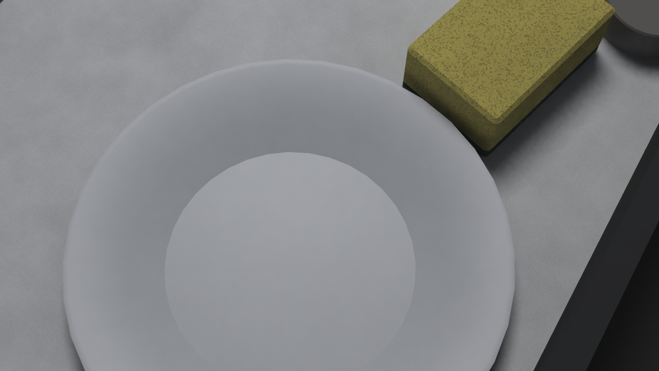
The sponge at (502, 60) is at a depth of 49.8 cm.
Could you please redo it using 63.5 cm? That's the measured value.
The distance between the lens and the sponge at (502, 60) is 63.5 cm.
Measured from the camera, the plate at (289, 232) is 63.9 cm away.
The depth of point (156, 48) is 69.6 cm.
